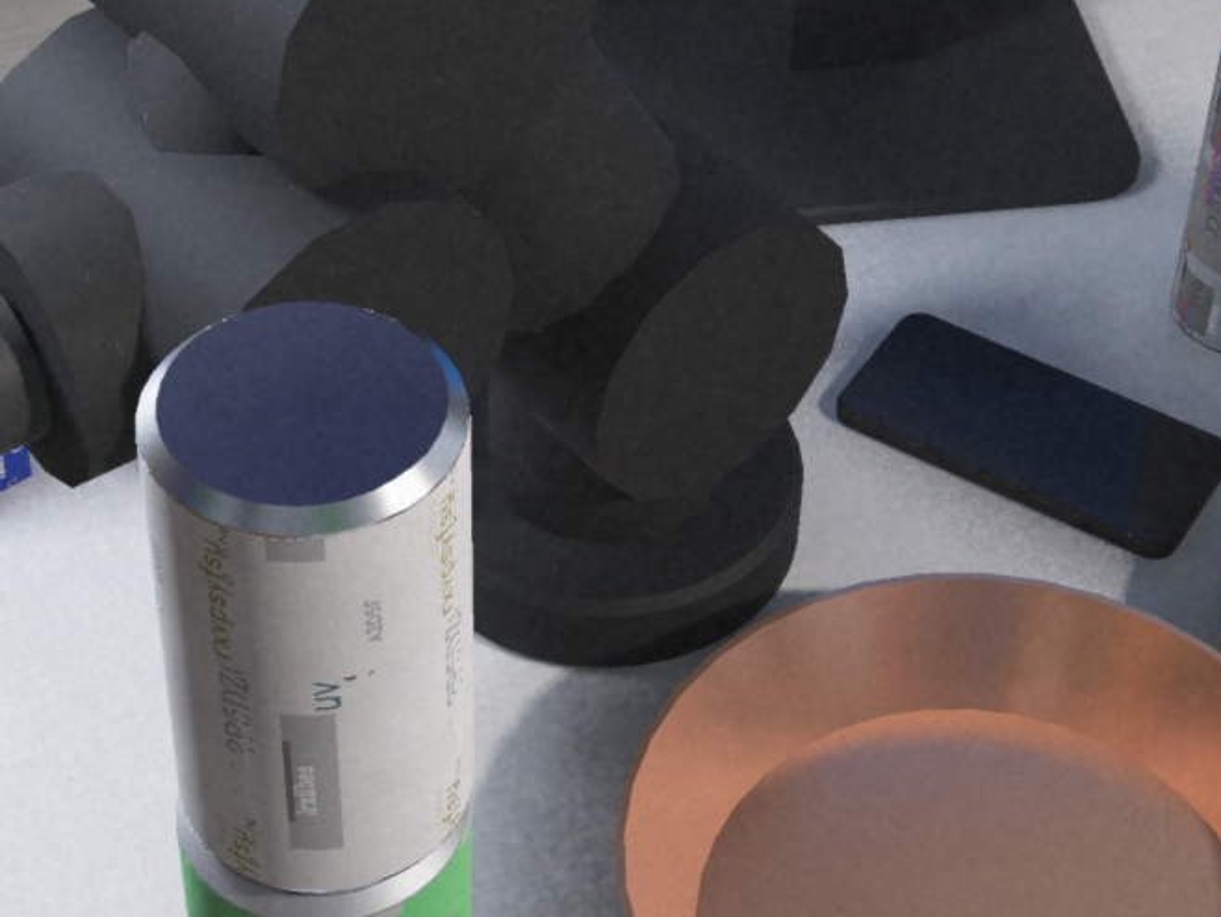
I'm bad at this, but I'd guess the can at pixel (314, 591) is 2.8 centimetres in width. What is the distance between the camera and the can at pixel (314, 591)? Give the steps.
True span ~ 6.4 cm
Endpoints: (157, 606), (472, 587)
Span in the image = sqrt((472 - 157)**2 + (606 - 587)**2) = 316 px
Focal length ~ 3030 px
Depth = focal length * true span / span in the image = 3030 * 6.4 / 316 = 61.4 cm
